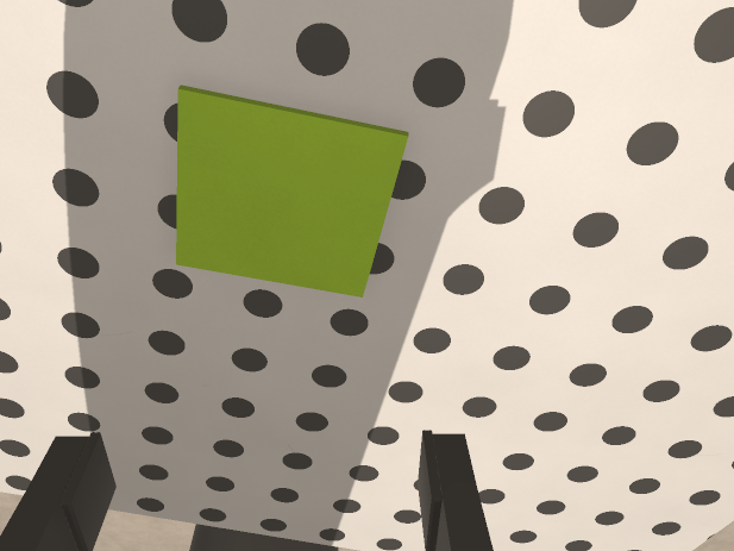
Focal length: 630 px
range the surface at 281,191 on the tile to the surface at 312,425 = 11.2cm
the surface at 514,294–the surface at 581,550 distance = 18cm
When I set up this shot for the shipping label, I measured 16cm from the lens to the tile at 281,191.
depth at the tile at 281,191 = 16cm
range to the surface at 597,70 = 13.9cm
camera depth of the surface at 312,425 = 23cm
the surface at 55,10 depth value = 13.4cm
